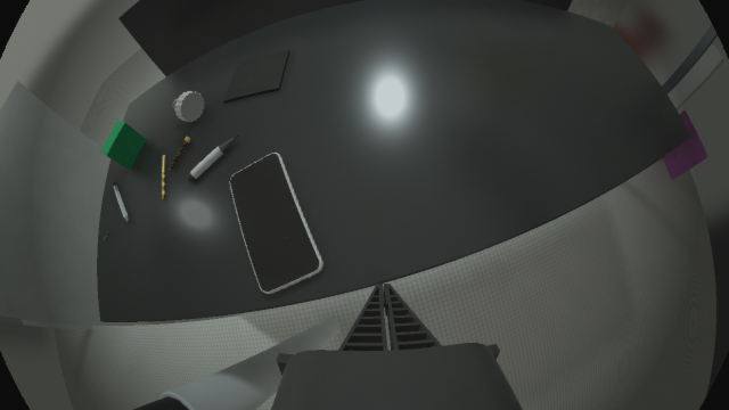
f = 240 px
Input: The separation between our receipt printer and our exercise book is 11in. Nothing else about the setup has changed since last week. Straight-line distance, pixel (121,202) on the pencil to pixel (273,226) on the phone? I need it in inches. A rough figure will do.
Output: Somewhere around 13in.
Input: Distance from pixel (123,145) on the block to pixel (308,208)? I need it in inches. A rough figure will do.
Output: Close to 15in.
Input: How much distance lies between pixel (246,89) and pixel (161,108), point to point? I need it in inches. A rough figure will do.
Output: Estimated: 9in.
